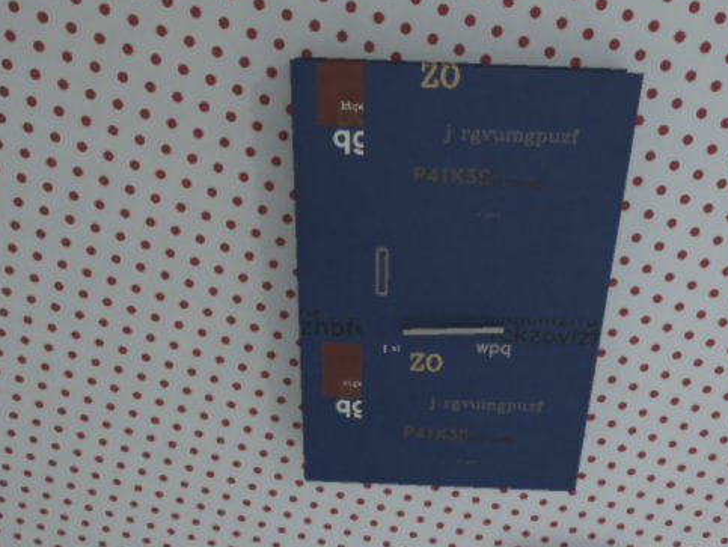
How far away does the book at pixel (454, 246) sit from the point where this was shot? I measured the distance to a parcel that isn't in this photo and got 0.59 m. about 0.284 m
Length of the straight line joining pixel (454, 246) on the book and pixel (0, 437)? about 0.265 m
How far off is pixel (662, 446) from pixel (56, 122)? about 0.33 m
